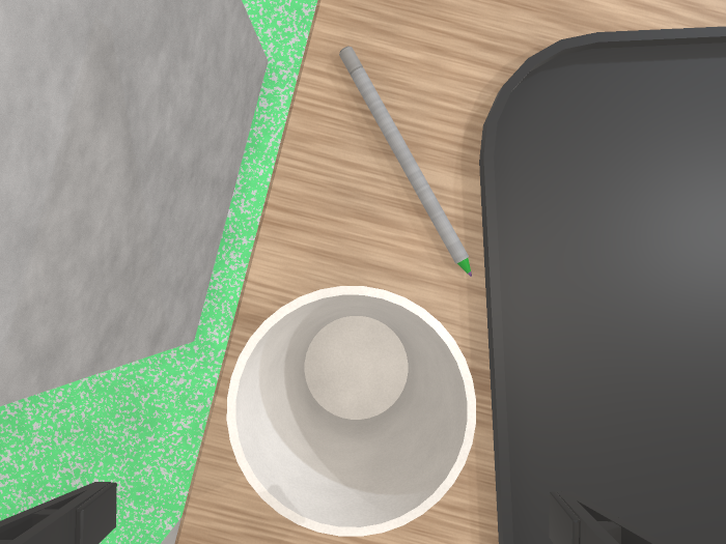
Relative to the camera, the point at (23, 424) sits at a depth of 119.6cm.
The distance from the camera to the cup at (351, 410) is 29.3cm.
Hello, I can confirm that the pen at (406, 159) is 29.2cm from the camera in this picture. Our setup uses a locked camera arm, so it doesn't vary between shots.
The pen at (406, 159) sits 29.2cm from the camera.
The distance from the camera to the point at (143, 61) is 67.1cm.
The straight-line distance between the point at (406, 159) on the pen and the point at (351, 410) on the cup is 12.8cm.
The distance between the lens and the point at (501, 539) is 28.8cm.
